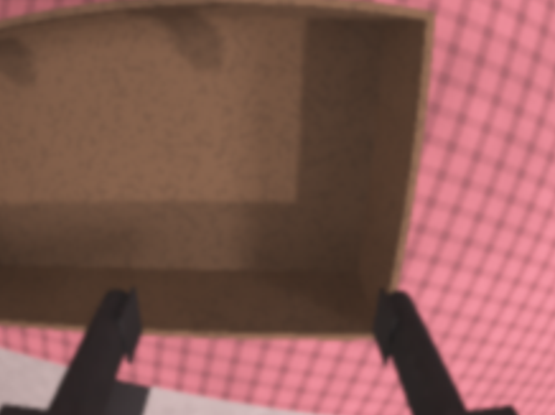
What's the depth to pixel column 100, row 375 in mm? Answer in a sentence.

Pixel column 100, row 375 is at a depth of 111 millimeters.

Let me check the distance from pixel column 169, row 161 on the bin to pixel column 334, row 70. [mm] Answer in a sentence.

The distance from pixel column 169, row 161 on the bin to pixel column 334, row 70 is 108 millimeters.

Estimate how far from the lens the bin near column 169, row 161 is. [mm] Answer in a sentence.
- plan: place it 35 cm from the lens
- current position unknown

The bin near column 169, row 161 is at a depth of 248 millimeters.

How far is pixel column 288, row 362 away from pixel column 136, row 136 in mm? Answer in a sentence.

A string stretched from pixel column 288, row 362 to pixel column 136, row 136 would measure 195 millimeters.

